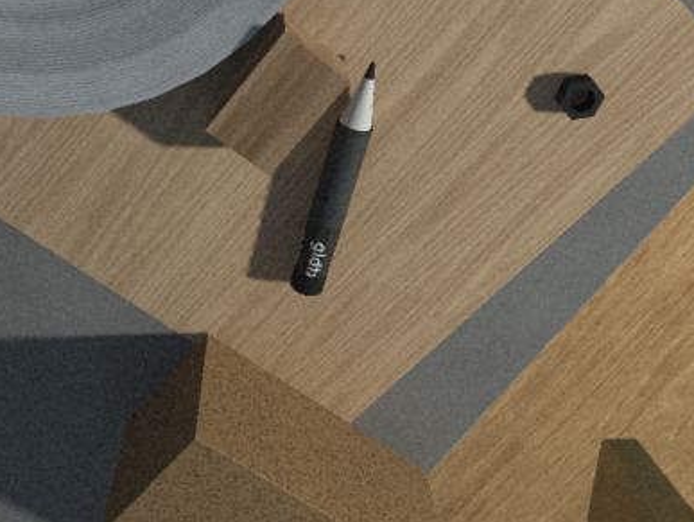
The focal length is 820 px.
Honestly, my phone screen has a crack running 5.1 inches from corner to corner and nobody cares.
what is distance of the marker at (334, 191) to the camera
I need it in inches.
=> It's about 13.8 inches away.
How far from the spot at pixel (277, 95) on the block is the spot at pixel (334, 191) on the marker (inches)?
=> Around 2.1 inches, point to point.
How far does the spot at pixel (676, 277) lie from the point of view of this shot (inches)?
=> Close to 49.4 inches.
